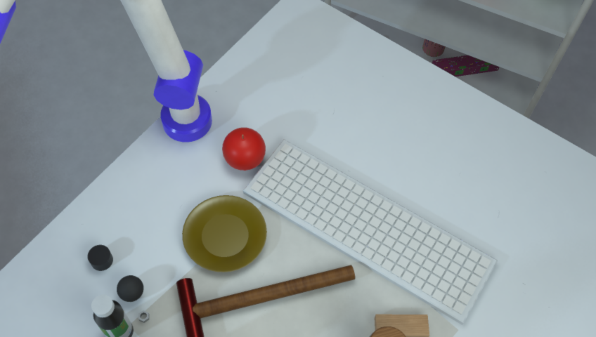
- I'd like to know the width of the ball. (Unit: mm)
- 42 millimeters
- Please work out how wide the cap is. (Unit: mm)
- 37 millimeters
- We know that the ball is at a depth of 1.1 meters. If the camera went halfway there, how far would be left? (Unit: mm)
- 550 millimeters
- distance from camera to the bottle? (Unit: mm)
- 1009 millimeters
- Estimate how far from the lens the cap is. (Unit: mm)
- 1142 millimeters
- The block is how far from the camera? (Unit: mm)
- 1103 millimeters
